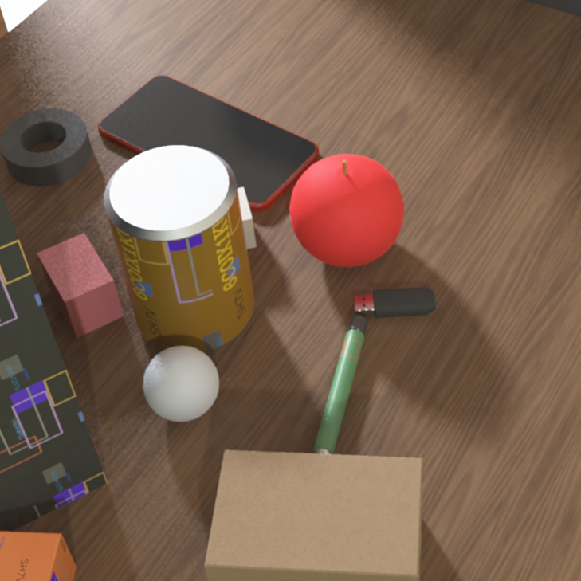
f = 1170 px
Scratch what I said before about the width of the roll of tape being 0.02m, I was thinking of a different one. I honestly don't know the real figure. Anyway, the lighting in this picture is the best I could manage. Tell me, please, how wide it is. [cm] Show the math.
Distance ≈ 81.0 cm
Opposite edges: (5, 161), (87, 133)
Size in the image = √((87 - 5)² + (161 - 133)²) = 87 px
Physical size = distance × size in the image / focal length = 81.0 × 87 / 1170 = 6.0 cm
